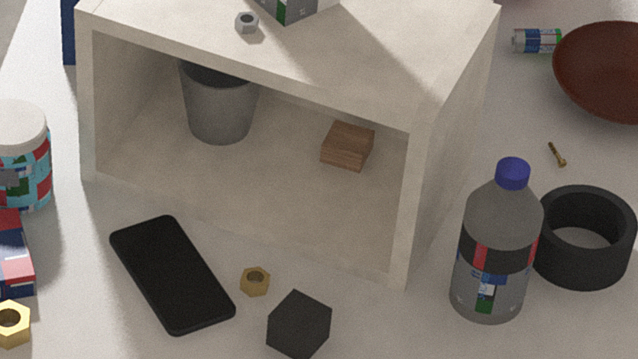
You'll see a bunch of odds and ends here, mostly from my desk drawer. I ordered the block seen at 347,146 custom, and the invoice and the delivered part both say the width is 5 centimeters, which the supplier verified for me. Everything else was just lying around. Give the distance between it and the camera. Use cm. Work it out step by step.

Real size = 5.0 cm (from the question)
Opposite edges: (325, 139), (370, 152)
Size in pixels = √((370 - 325)² + (152 - 139)²) = 47 px
Focal length ≈ 1770 px
Depth = focal length × real size / size in pixels = 1770 × 5.0 / 47 = 188.3 cm
